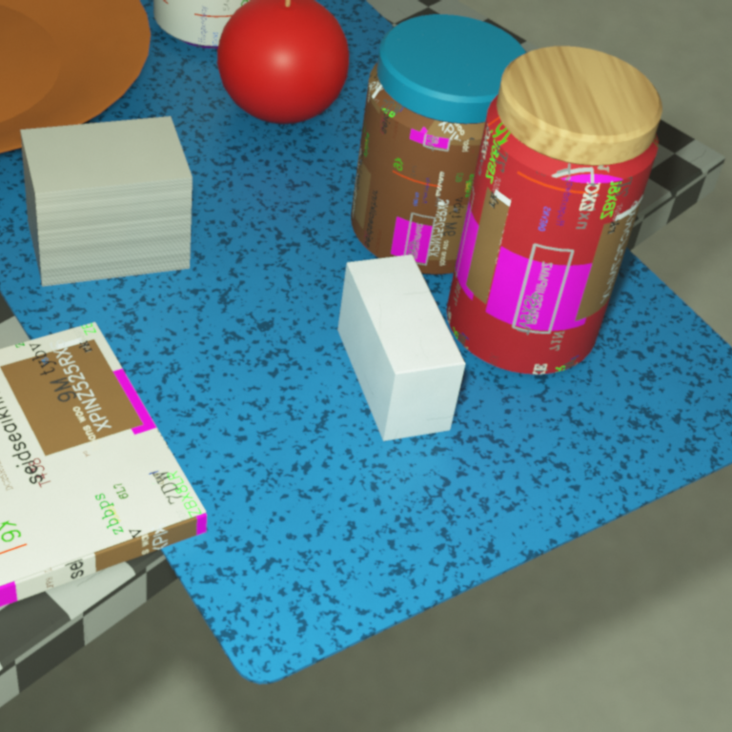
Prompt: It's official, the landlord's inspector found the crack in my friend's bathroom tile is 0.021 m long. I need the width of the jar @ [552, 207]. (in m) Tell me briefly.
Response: Probably around 0.072 m.

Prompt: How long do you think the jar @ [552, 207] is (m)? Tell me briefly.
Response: Roughly 0.149 m at its longest.

